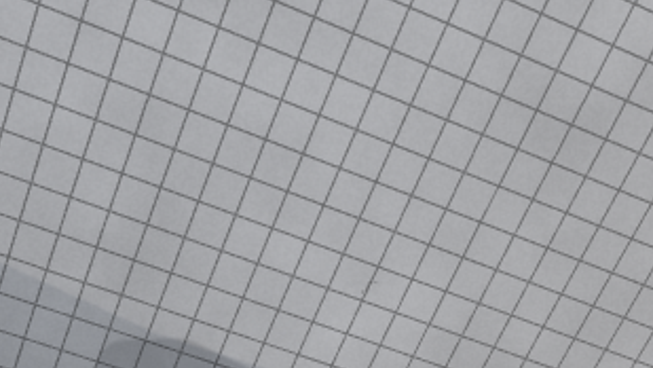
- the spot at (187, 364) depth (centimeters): 14.3
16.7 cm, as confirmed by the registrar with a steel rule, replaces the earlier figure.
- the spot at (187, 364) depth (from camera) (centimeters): 16.7
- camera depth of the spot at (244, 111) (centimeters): 15.9
